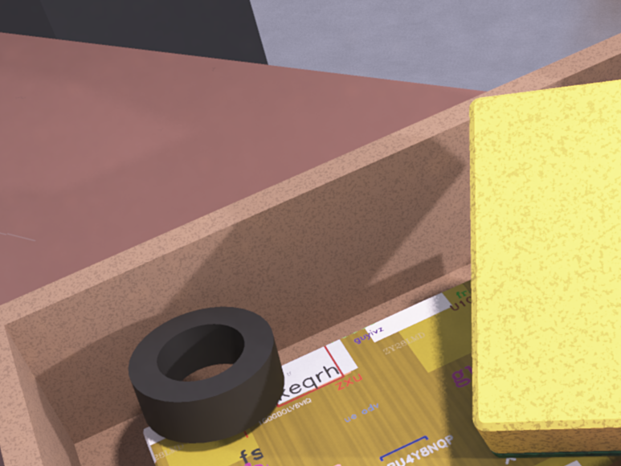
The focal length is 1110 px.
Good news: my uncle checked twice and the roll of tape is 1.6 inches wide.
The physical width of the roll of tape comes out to 1.6 inches.
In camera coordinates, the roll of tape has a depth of 11.6 inches.
